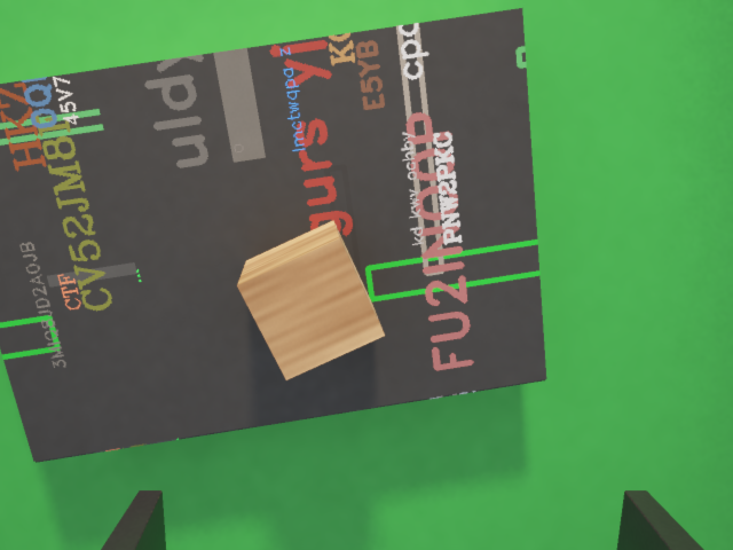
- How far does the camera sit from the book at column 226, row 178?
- 19.4 centimetres
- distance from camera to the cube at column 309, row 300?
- 17.4 centimetres
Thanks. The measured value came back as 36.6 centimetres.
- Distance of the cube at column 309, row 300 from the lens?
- 36.6 centimetres
